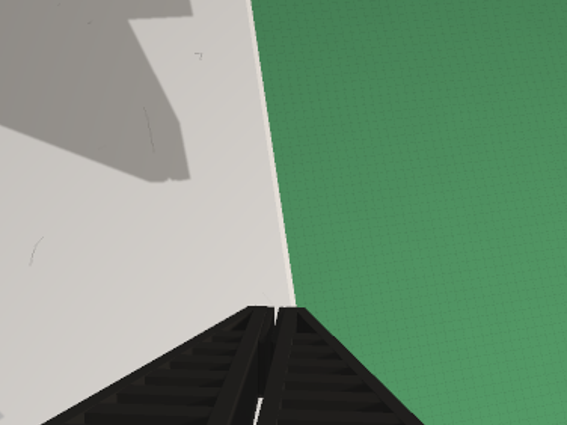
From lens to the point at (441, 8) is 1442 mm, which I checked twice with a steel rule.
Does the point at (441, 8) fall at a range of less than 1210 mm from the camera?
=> Nope.
